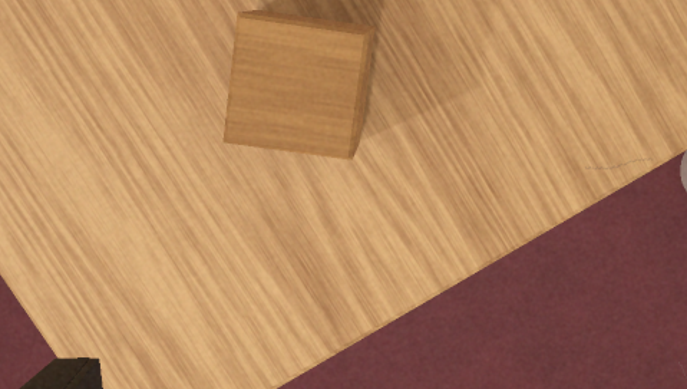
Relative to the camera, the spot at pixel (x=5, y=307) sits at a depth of 123 cm.
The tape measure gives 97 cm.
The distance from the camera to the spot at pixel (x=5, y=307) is 97 cm.
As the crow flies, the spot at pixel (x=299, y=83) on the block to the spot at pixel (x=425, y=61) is 4 cm.
